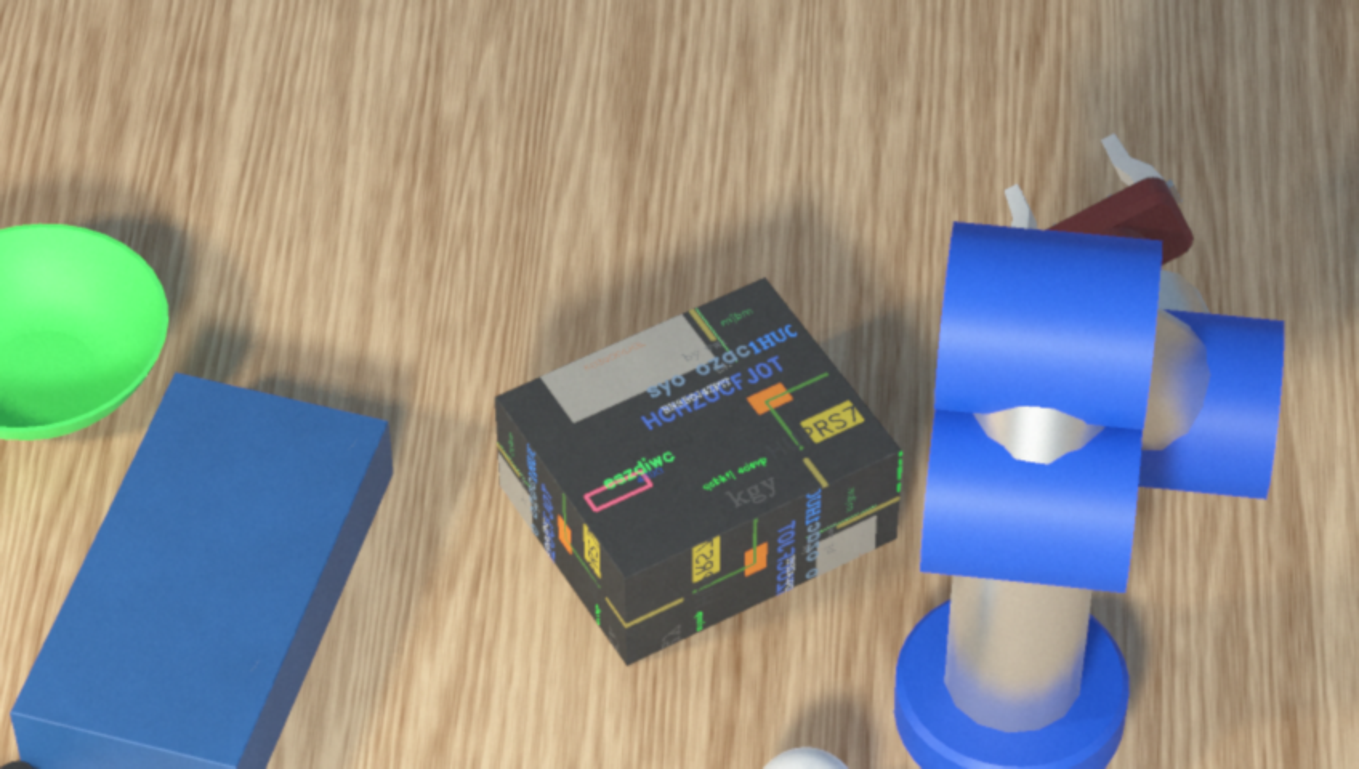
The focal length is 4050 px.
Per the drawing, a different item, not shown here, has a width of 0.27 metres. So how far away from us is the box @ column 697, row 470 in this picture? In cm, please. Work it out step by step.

Physical size ≈ 19.5 cm
Edges: (540, 541), (855, 392)
Size in pixels = √((855 − 540)² + (541 − 392)²) = 348 px
Distance from the camera = focal length × physical size ÷ size in pixels = 4050 × 19.5 ÷ 348 = 226.9 cm
